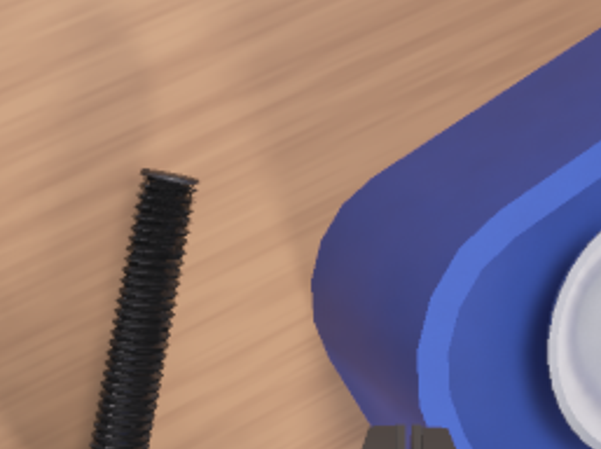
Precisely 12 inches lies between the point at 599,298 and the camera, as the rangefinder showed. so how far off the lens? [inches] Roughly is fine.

It's 12 inches, as stated.

